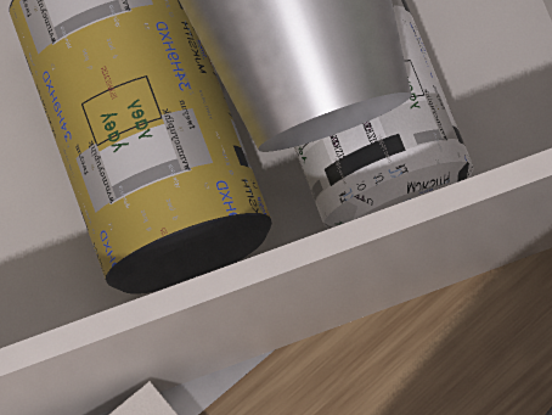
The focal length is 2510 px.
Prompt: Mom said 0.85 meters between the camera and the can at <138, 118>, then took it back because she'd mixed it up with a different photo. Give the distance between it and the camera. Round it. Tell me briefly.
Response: The camera is 0.93 meters from the can at <138, 118>.

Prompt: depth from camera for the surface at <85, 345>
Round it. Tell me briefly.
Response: Approximately 0.85 meters.

